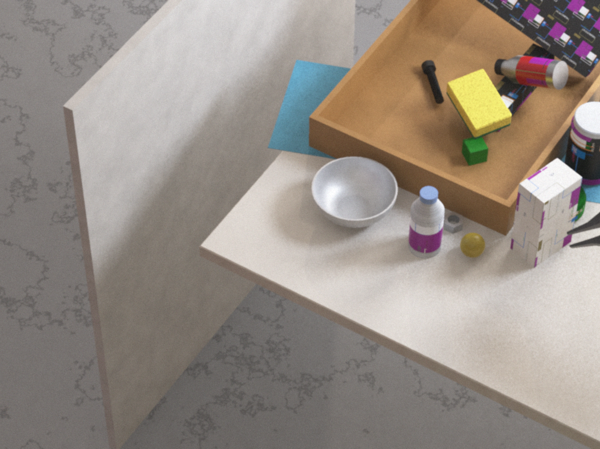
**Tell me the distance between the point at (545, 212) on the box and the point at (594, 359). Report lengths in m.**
I'd say 0.25 m.

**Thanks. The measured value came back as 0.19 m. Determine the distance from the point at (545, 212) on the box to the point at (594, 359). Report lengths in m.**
It comes to 0.19 m.

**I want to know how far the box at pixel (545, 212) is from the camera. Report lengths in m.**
2.26 m from the camera.

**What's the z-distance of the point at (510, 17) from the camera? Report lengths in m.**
That's 2.53 m.

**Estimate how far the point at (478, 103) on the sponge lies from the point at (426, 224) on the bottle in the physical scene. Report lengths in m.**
I get 0.23 m.

